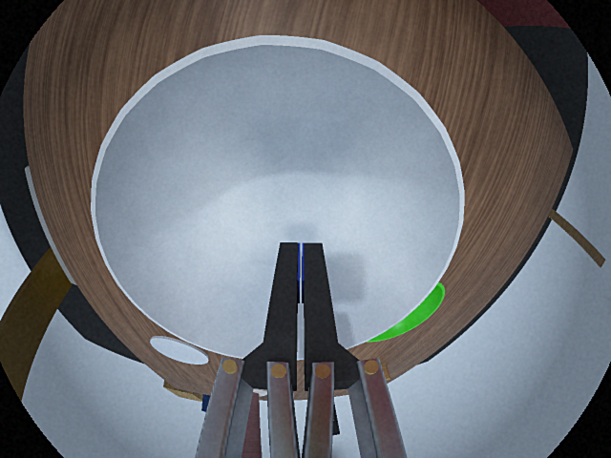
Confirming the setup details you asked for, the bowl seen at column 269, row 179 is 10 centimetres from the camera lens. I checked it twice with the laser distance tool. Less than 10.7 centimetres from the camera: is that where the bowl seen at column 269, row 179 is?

Yes

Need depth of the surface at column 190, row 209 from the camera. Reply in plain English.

The camera is separated from the surface at column 190, row 209 by 9.7 centimetres.

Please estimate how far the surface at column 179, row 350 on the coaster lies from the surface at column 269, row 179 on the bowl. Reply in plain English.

The surface at column 179, row 350 on the coaster and the surface at column 269, row 179 on the bowl are 26.5 centimetres apart.

